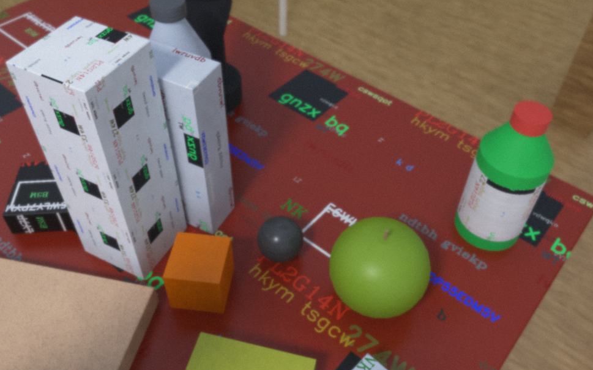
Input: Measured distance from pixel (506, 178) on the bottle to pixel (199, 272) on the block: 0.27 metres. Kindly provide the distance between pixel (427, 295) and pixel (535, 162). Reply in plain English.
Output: I get 0.15 metres.
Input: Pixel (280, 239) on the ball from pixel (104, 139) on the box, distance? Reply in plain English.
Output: I get 0.181 metres.
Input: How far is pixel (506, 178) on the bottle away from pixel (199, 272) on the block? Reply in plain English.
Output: No need to estimate: it's 0.27 metres.
